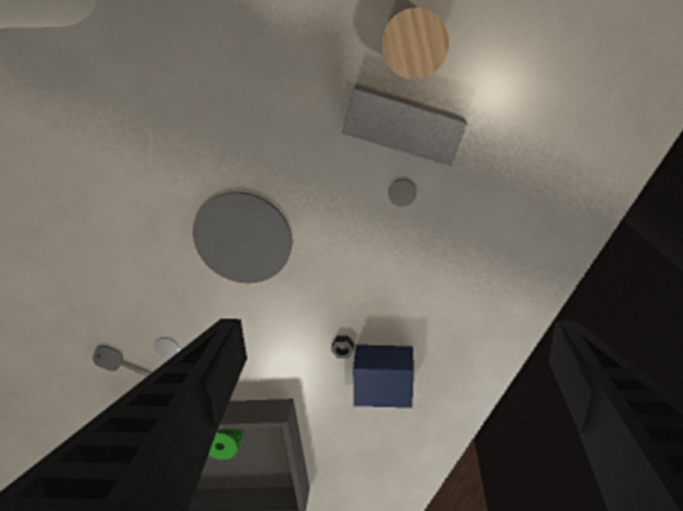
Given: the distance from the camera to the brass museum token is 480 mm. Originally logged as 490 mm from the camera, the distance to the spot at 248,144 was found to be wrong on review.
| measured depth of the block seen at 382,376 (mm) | 442 |
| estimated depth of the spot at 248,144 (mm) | 394 |
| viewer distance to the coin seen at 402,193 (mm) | 397 |
